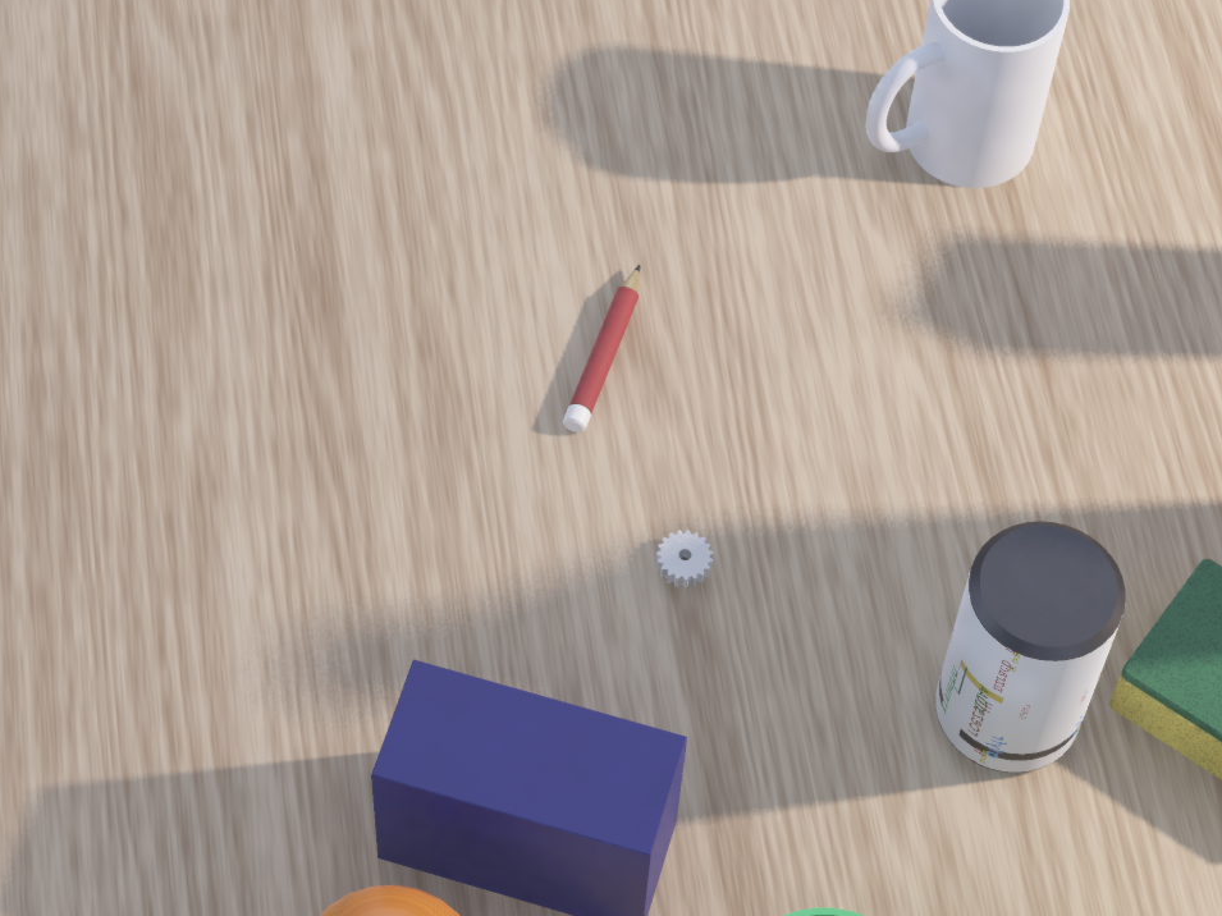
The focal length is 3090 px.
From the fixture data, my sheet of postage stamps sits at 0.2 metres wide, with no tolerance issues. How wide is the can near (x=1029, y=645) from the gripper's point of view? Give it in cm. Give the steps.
Distance from the camera: about 131.2 cm
Opposite edges: (956, 623), (1101, 671)
Apparent size = sqrt((1101 - 956)^2 + (671 - 623)^2) = 153 px
True size = distance from the camera * apparent size / focal length = 131.2 * 153 / 3090 = 6.5 cm
